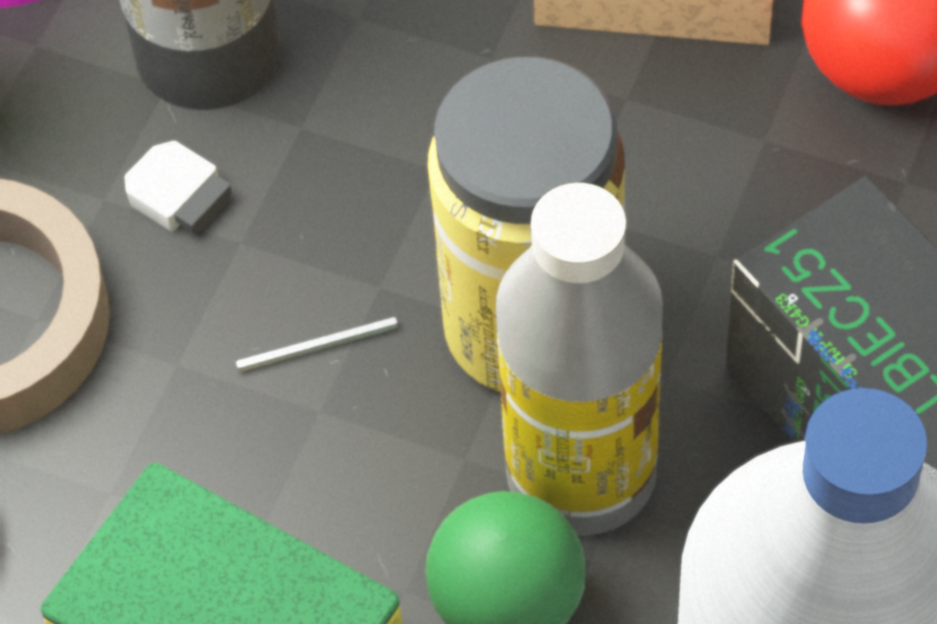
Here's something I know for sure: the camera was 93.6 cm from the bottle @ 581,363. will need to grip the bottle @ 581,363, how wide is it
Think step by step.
Distance from the camera = 93.6 cm (given)
Edge pixels: (499, 359), (660, 359)
Apparent span = 660 − 499 = 161 px
Focal length ≈ 2750 px
Real span = distance from the camera × apparent span / focal length = 93.6 × 161 / 2750 = 5.5 cm
